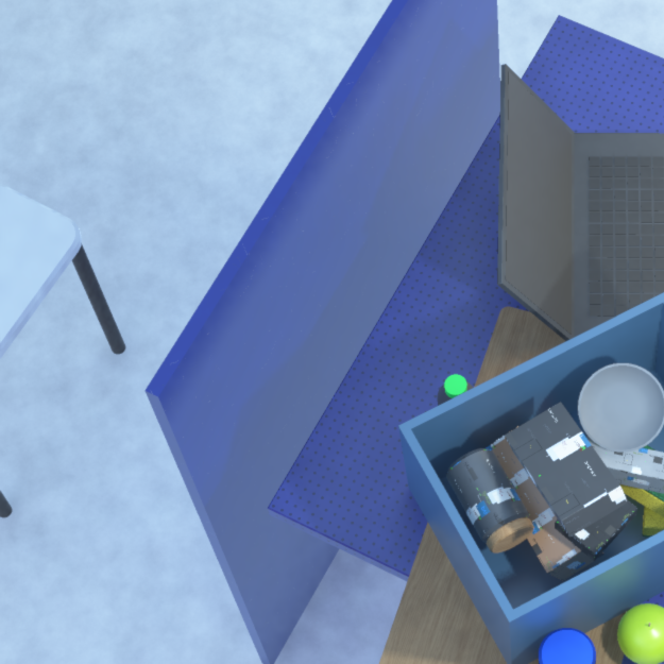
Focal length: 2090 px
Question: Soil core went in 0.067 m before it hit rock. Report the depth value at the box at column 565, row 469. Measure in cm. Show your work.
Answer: Real size ≈ 8.7 cm
Endpoints: (537, 487), (594, 449)
Size in the image = √((594 - 537)² + (487 - 449)²) = 69 px
Distance = focal length · real size / size in the image = 2090 · 8.7 / 69 = 263.5 cm
